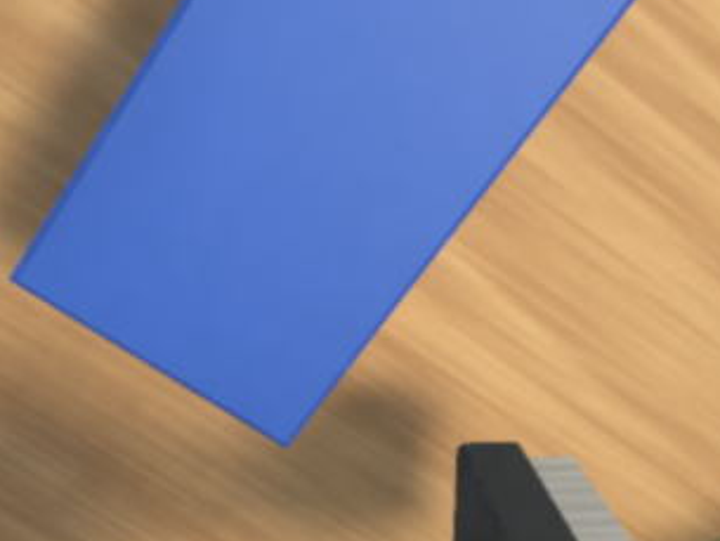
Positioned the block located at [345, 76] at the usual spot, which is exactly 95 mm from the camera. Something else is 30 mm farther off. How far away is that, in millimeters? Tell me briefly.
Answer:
That comes to 125 mm.
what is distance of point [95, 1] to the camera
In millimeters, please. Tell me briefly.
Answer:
Seen from the camera, point [95, 1] lies at a depth of 116 mm.
